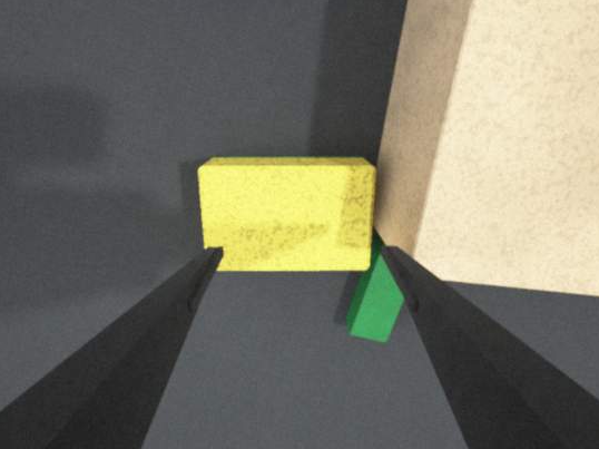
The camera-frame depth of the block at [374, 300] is 224 mm.
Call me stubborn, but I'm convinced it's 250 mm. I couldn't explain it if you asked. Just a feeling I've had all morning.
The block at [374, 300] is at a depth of 224 mm.
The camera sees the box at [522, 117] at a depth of 127 mm.
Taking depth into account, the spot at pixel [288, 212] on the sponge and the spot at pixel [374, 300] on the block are 86 mm apart.
